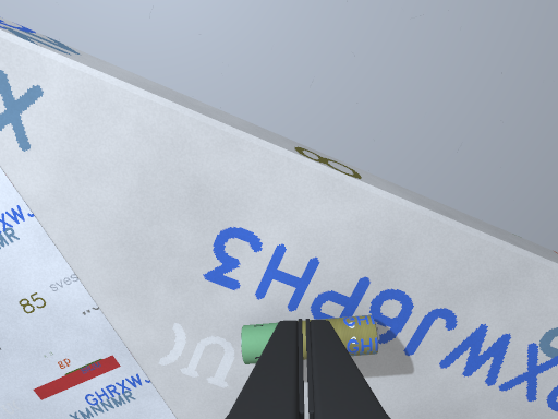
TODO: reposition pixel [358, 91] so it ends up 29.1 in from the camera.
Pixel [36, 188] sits 6.1 in from the camera.
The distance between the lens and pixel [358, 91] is 30.1 in.
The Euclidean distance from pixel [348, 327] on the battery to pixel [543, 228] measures 33 in.
